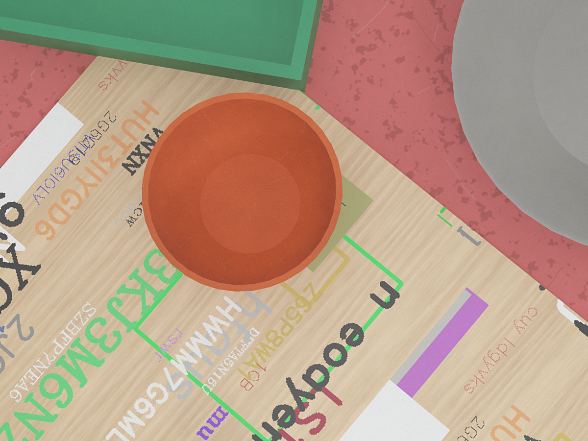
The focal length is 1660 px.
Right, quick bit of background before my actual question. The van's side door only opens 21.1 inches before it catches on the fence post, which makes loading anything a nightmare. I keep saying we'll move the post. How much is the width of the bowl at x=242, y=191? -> The span of the bowl at x=242, y=191 from edge to edge is 3.6 inches.
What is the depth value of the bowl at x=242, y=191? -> The bowl at x=242, y=191 is at a depth of 31.3 inches.
